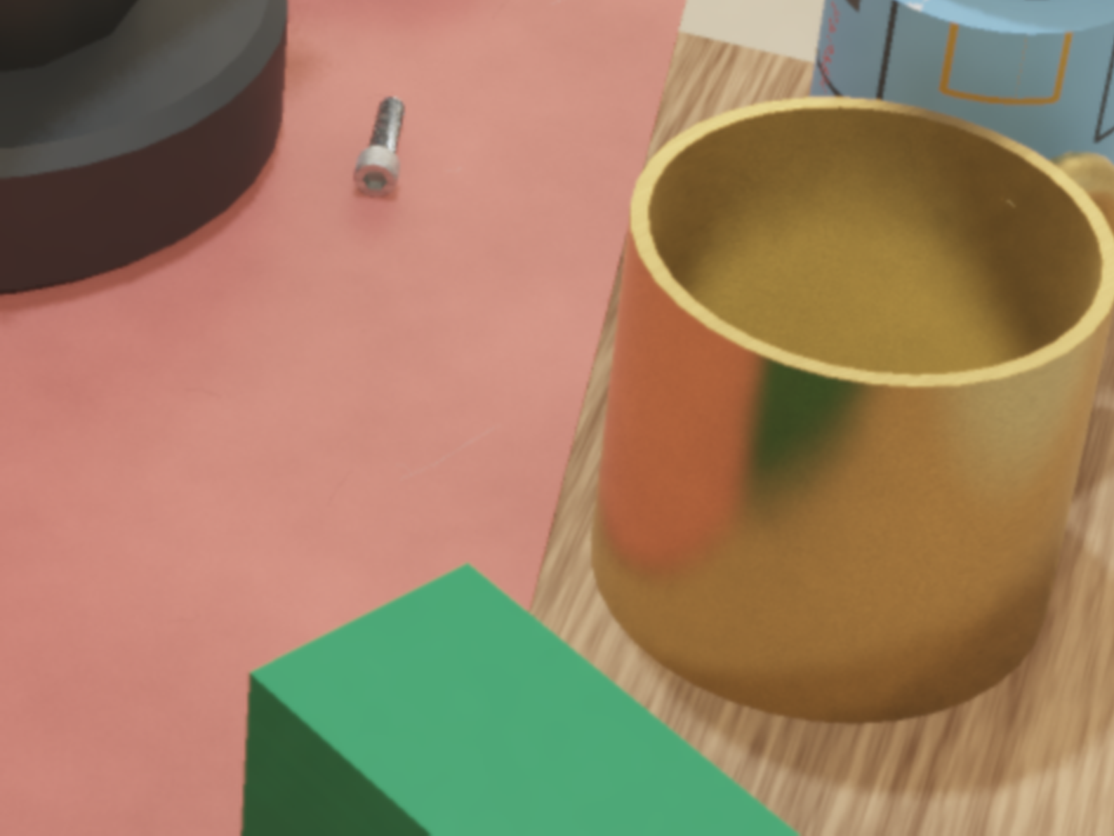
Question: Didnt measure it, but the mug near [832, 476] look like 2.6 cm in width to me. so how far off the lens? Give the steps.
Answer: True size ≈ 8.4 cm
Endpoints: (613, 364), (1080, 457)
Size in the image = sqrt((1080 - 613)^2 + (457 - 364)^2) = 476 px
Focal length ≈ 3660 px
Distance from the camera = focal length * true size / size in the image = 3660 * 8.4 / 476 = 64.6 cm
